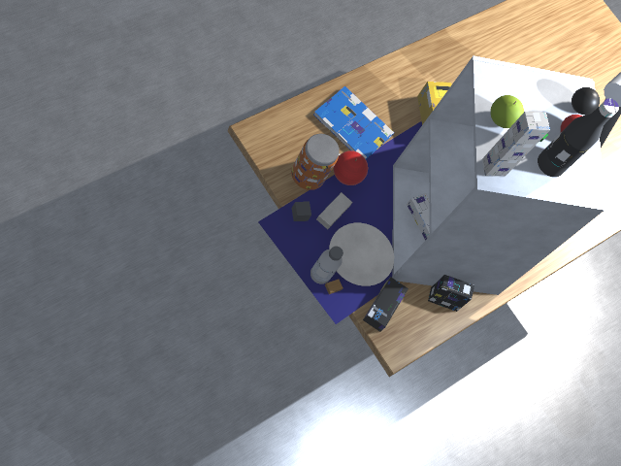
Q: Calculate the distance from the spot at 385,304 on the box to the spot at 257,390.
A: 2.7ft.
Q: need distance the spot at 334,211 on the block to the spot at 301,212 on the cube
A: 0.3ft.
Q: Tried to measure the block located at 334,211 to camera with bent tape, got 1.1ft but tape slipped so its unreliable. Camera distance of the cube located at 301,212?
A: 7.7ft.
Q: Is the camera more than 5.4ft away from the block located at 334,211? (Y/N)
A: Y.
